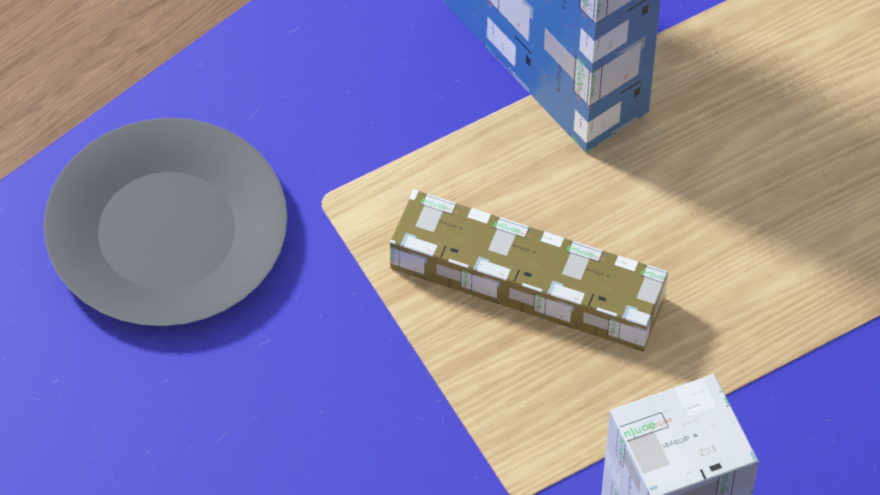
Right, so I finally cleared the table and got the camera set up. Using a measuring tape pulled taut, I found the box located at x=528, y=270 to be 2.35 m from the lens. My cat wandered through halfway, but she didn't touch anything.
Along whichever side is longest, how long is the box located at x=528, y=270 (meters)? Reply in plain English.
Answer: Along its longest axis, the box located at x=528, y=270 measures 0.2 m.
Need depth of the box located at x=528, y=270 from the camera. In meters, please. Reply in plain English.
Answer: The box located at x=528, y=270 sits 2.35 m from the camera.
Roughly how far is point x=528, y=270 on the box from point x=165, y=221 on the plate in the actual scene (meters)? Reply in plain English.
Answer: Between point x=528, y=270 on the box and point x=165, y=221 on the plate, the distance is 0.28 m.
